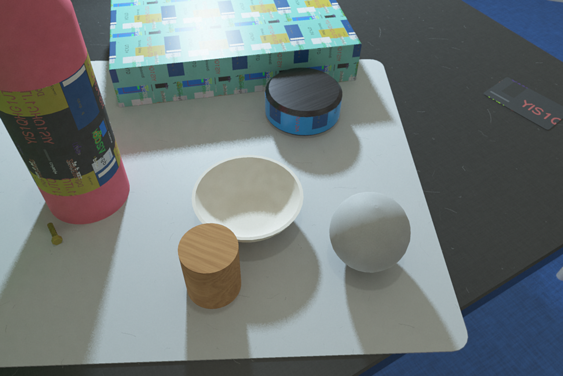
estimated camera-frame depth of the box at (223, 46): 547 mm.
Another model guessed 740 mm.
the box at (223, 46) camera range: 547 mm.
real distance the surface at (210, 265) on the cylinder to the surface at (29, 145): 167 mm.
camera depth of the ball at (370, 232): 369 mm.
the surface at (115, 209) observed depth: 450 mm.
